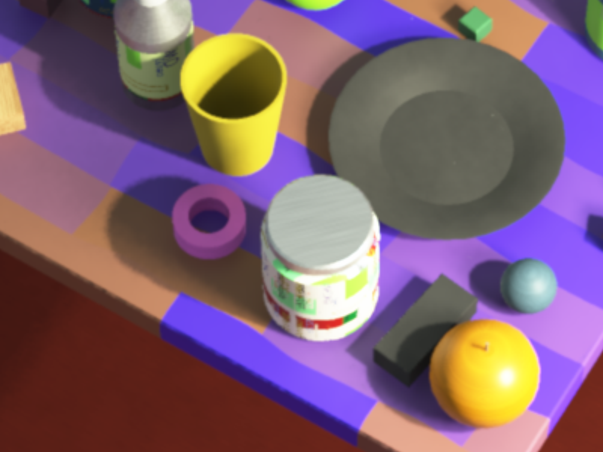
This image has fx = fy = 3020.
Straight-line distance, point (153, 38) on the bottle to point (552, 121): 1.1 feet.
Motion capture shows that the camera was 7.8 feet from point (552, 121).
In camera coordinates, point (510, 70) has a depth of 7.9 feet.
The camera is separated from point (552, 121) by 7.8 feet.
